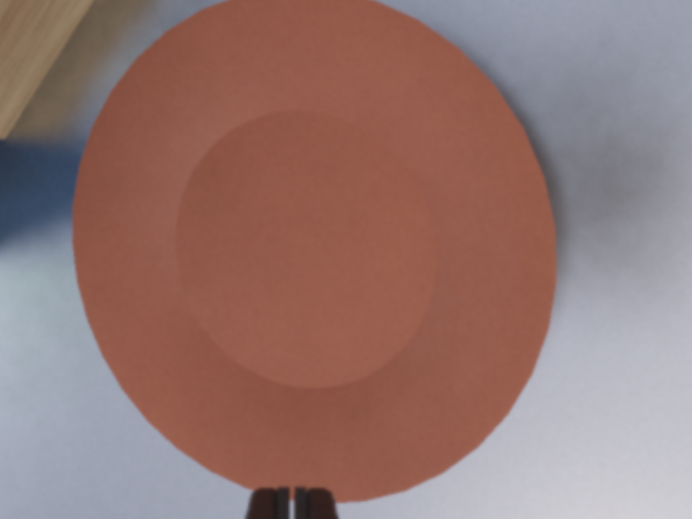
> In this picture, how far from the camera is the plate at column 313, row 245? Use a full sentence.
The plate at column 313, row 245 is at a depth of 9.9 inches.
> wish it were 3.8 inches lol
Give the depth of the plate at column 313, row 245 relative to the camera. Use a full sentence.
The depth of the plate at column 313, row 245 is 9.9 inches.
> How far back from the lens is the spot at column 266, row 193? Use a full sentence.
The spot at column 266, row 193 is at a depth of 10 inches.
